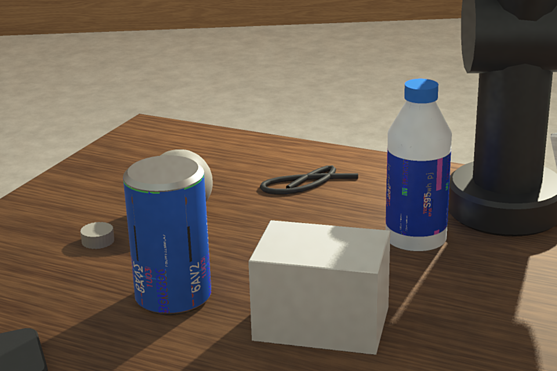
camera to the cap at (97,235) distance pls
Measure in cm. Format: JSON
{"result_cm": 94.5}
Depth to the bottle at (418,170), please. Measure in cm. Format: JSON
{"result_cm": 89.4}
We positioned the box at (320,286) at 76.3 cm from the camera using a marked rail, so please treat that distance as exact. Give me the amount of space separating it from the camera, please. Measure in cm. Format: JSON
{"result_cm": 76.3}
